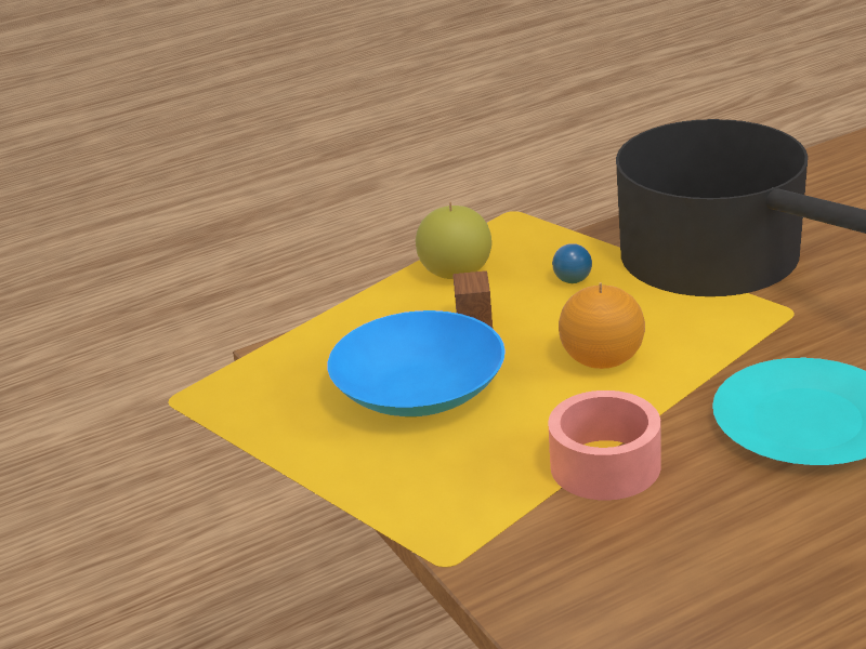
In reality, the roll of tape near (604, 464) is 0.09 m wide.
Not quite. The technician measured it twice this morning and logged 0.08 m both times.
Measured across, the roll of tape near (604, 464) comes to 0.08 m.
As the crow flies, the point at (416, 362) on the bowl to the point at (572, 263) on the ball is 0.18 m.
